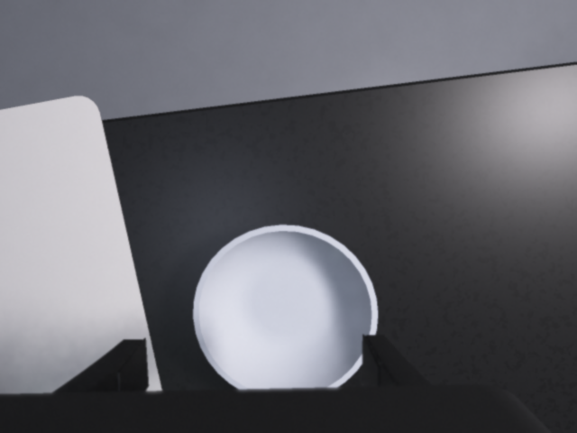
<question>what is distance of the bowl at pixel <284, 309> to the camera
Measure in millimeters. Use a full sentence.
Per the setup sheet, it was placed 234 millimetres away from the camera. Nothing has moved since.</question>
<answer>The z-distance from the camera to the bowl at pixel <284, 309> is 234 millimetres.</answer>
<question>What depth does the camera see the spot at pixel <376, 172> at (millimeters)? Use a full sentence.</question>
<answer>Seen from the camera, the spot at pixel <376, 172> lies at a depth of 226 millimetres.</answer>
